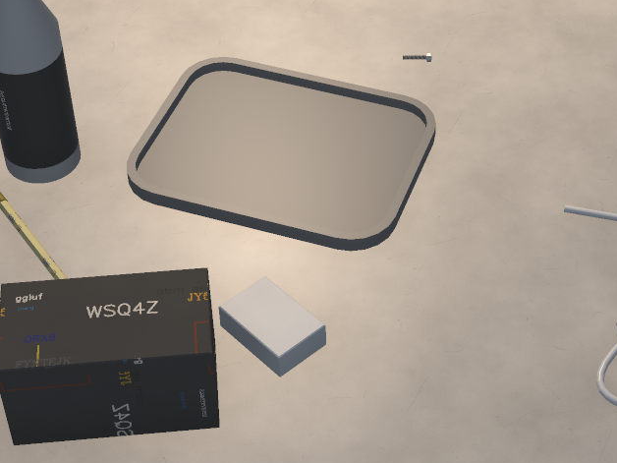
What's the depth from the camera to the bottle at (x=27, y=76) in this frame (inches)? 42.9 inches
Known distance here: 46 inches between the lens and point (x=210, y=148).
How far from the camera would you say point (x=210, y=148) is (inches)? 46 inches
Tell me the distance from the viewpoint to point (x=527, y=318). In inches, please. 41.2 inches
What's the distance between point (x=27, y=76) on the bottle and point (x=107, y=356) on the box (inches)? 9.5 inches
